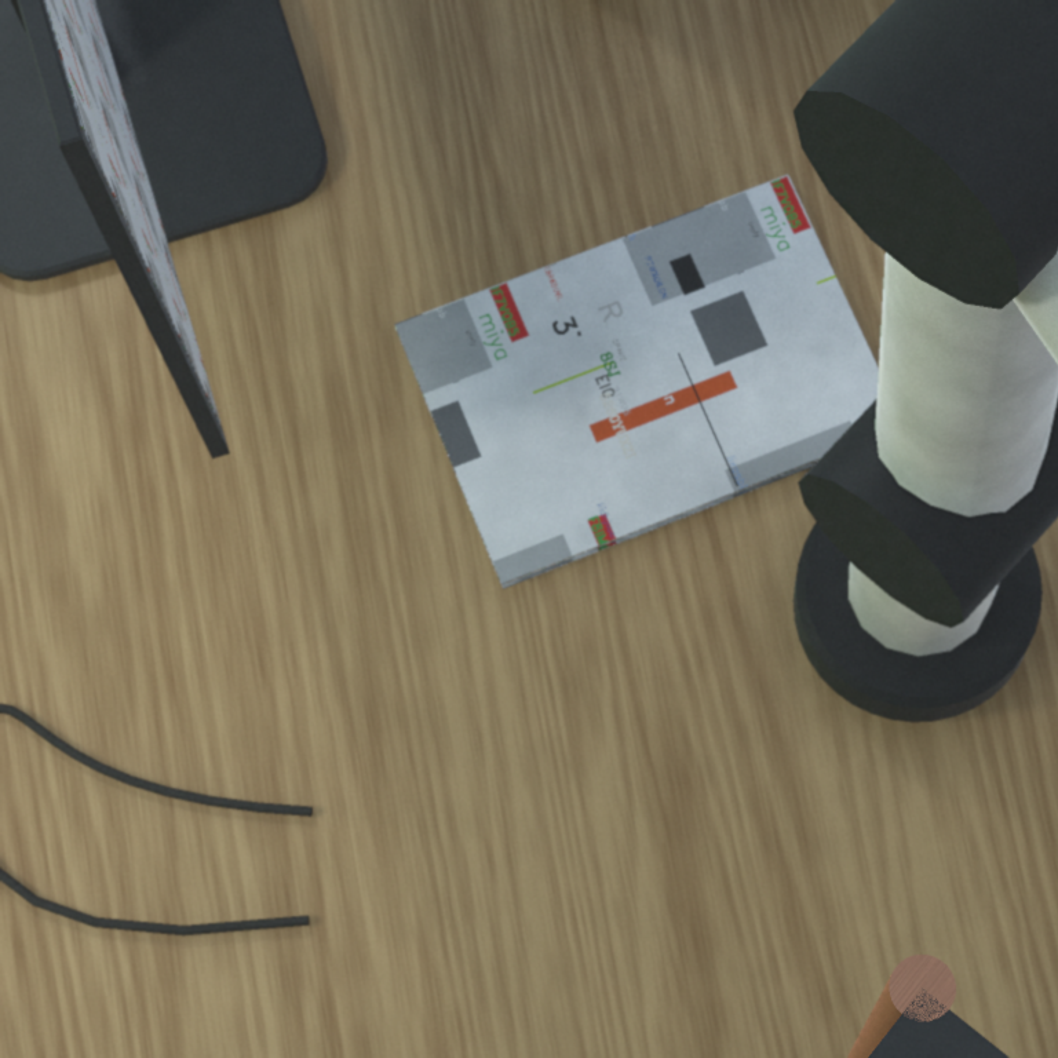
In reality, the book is 0.5 feet wide.
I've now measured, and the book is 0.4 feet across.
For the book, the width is 0.4 feet.
